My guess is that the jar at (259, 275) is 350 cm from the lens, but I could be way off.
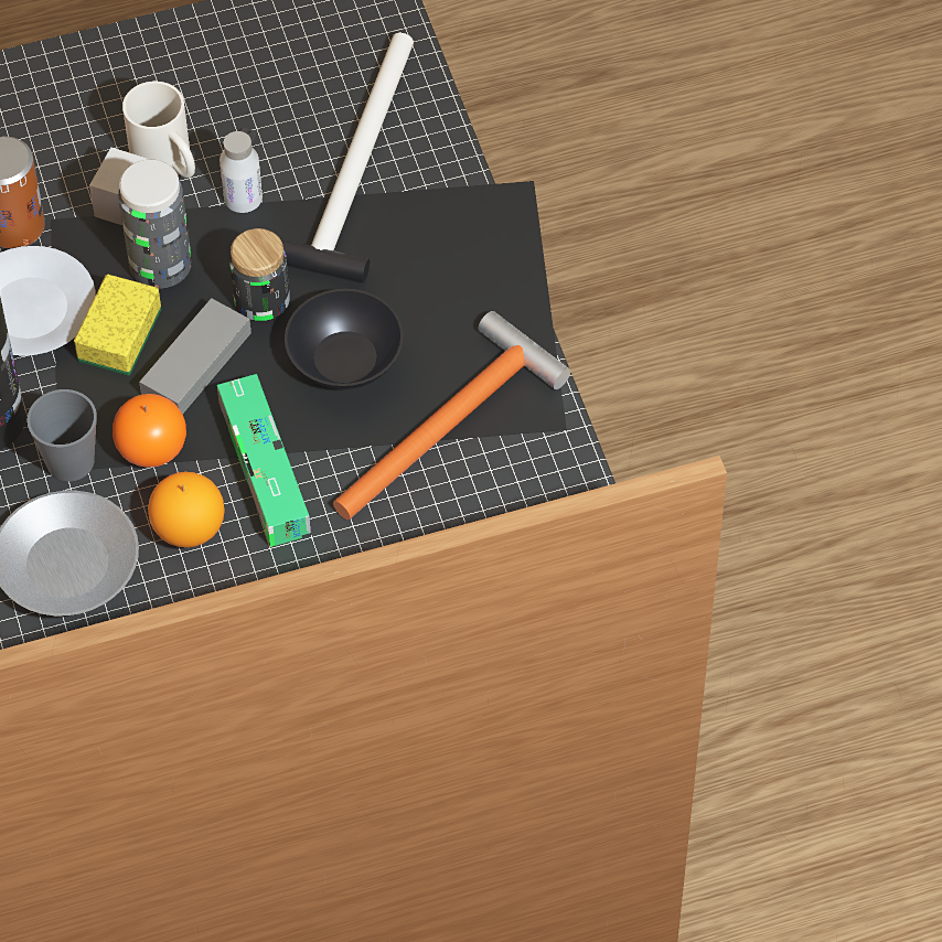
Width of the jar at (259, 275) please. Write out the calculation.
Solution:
Depth ≈ 355.7 cm
Edge pixels: (232, 277), (287, 271)
Apparent size = √((287 − 232)² + (277 − 271)²) = 55 px
Focal length ≈ 3360 px
Actual size = depth × apparent size / focal length = 355.7 × 55 / 3360 = 5.8 cm
